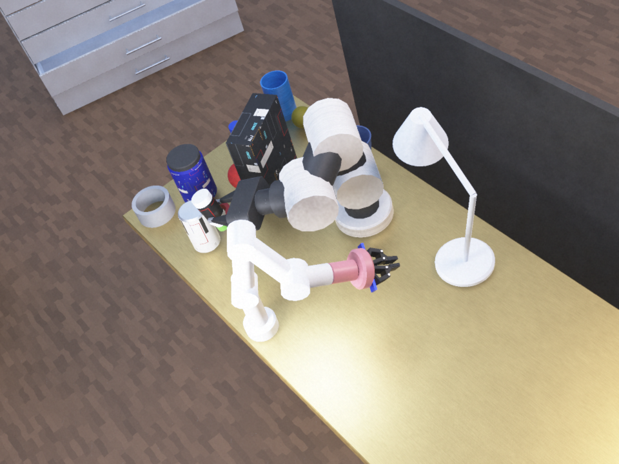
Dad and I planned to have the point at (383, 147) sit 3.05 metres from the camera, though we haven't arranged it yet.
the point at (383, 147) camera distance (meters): 2.45
